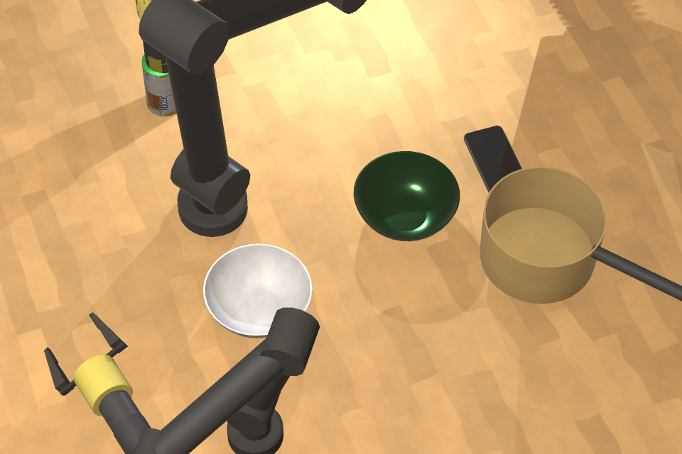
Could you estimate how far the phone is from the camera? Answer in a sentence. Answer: In camera coordinates, the phone has a depth of 2.97 m.
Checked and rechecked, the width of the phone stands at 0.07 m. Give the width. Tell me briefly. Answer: For the phone, the width is 0.07 m.
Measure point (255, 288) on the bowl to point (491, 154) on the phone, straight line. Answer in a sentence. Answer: As the crow flies, point (255, 288) on the bowl to point (491, 154) on the phone is 0.48 m.
